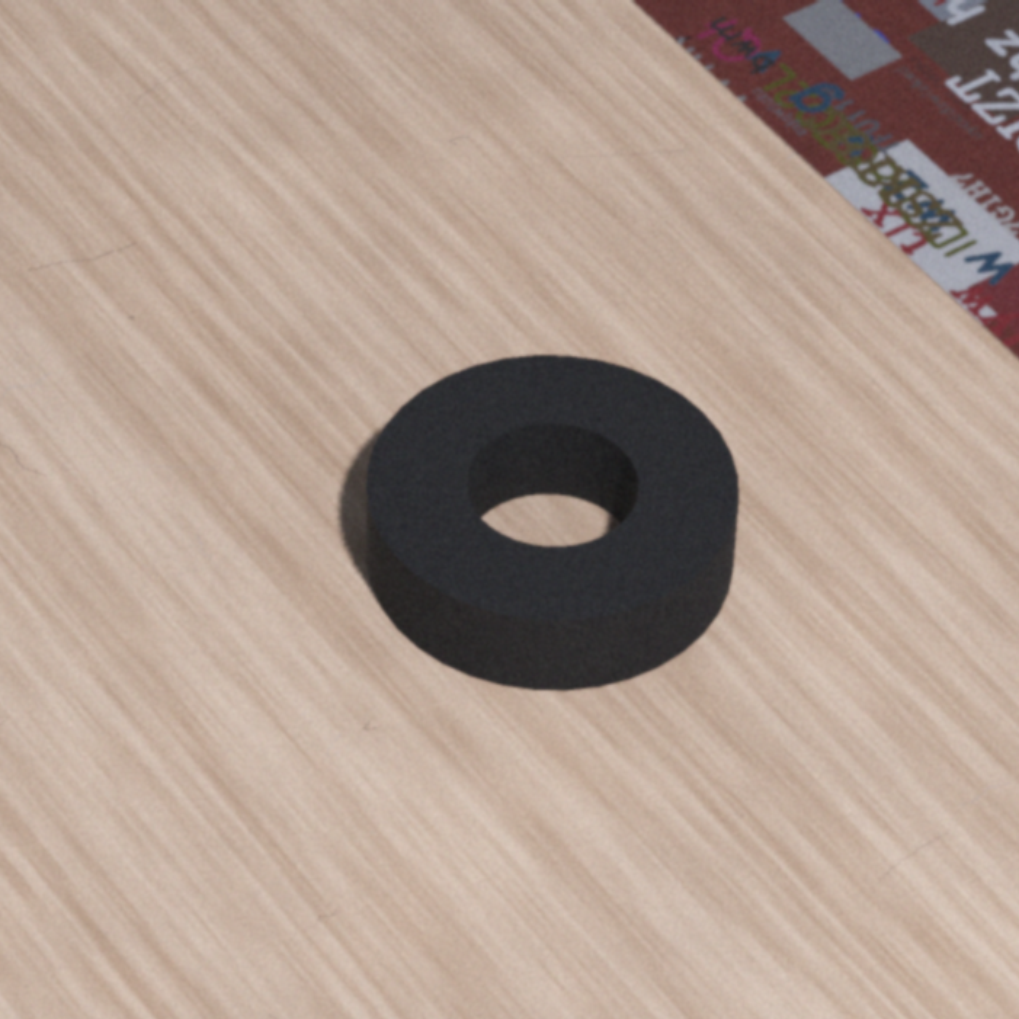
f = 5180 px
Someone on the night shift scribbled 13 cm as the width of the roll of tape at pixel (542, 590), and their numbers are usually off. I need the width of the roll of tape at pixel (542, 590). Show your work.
Depth ≈ 95.4 cm
Edges: (367, 522), (736, 522)
Span in the image = 736 - 367 = 369 px
Actual span = depth × span in the image / focal length = 95.4 × 369 / 5180 = 6.8 cm
